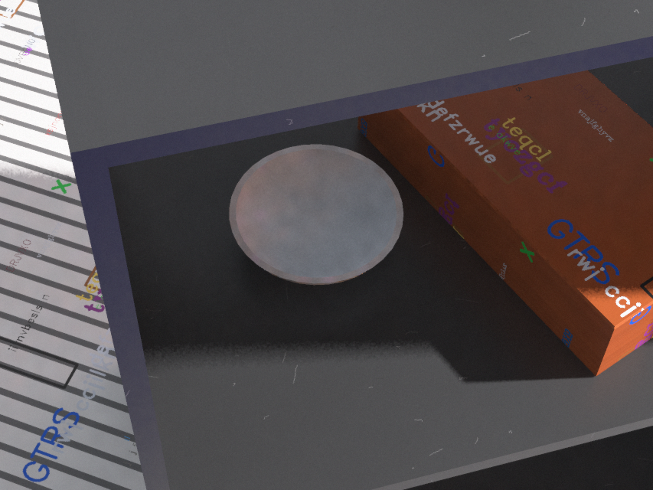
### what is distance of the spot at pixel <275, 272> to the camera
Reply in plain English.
Its depth is about 0.538 metres.

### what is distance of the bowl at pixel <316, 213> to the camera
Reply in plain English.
That's 0.578 metres.

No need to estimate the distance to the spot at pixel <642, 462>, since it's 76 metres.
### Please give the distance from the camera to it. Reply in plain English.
76 metres can't be right. It looks like about 0.773 metres.

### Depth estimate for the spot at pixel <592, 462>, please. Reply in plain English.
I'd estimate 0.772 metres.

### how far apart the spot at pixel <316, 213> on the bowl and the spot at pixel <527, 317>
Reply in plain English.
It's about 0.106 metres.

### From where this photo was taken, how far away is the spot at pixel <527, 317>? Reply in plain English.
Approximately 0.552 metres.

